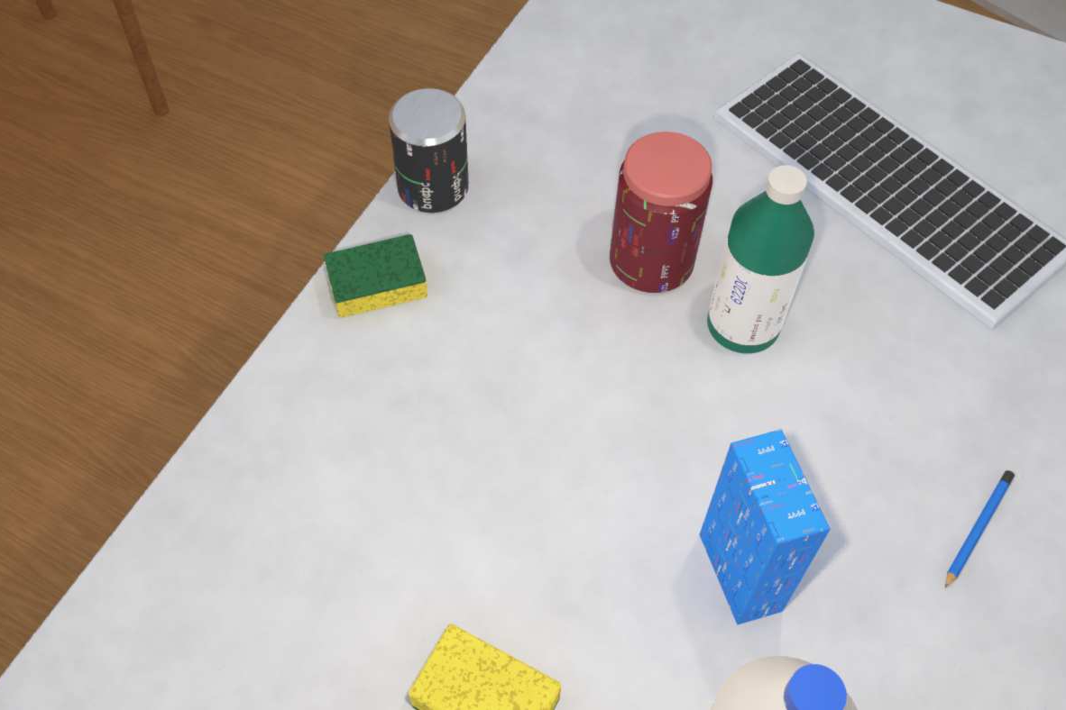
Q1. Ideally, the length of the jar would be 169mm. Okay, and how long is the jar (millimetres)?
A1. ~156mm

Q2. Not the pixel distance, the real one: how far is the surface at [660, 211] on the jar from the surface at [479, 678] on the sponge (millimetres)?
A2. ~427mm

